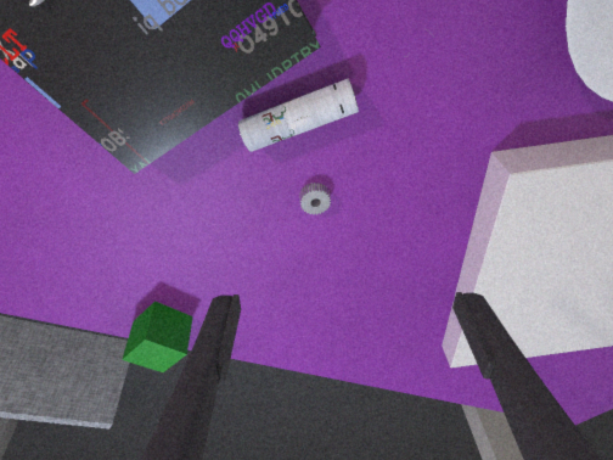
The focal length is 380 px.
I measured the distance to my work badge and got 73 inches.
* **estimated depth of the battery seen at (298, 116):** 8 inches.
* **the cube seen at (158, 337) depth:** 12 inches.
